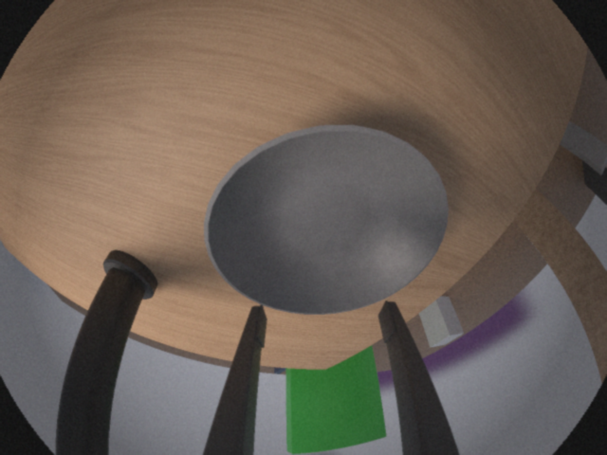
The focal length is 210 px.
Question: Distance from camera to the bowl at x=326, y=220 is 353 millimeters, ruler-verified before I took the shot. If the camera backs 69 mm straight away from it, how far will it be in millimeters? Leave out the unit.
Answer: 422

